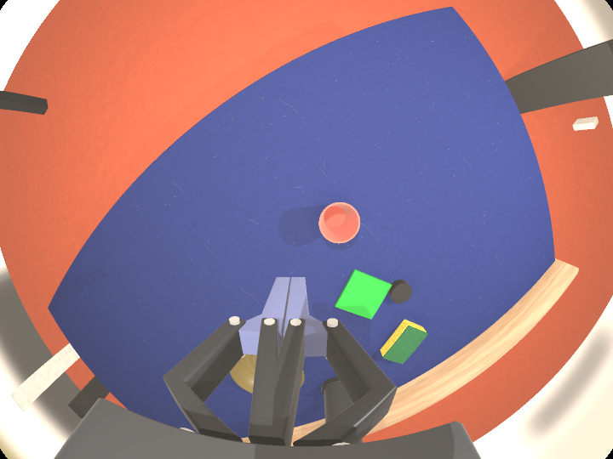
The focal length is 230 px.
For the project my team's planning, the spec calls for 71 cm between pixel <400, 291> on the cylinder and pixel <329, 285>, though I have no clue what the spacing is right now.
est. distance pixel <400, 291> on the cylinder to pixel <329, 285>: 15.7 cm
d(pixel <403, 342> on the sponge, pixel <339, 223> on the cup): 32.9 cm
